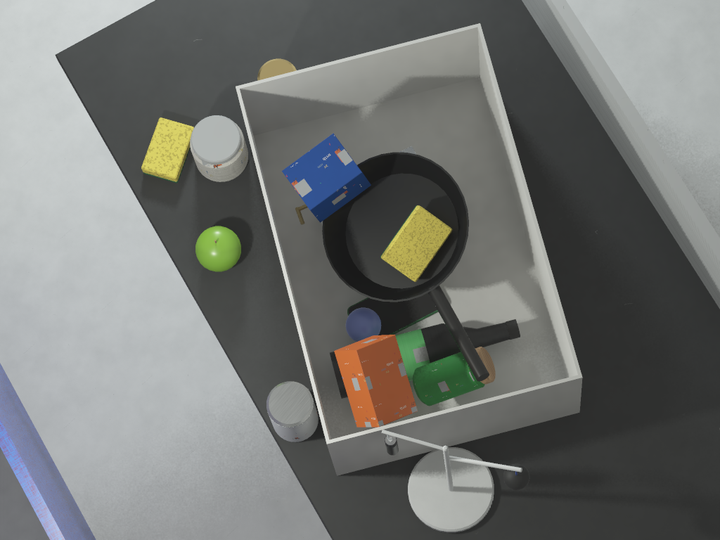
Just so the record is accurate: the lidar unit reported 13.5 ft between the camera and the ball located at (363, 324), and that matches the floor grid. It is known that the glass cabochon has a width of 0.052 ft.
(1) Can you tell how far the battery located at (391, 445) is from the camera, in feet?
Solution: 12.7 ft
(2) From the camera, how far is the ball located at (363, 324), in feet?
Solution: 13.5 ft
